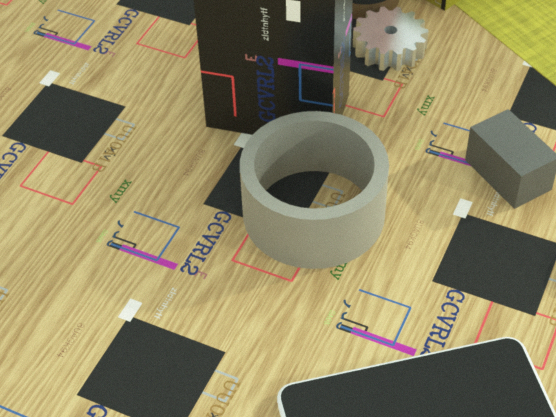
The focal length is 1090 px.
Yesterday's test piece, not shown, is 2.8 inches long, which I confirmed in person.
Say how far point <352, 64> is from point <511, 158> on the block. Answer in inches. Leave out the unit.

6.5

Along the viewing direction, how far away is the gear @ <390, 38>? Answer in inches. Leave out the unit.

32

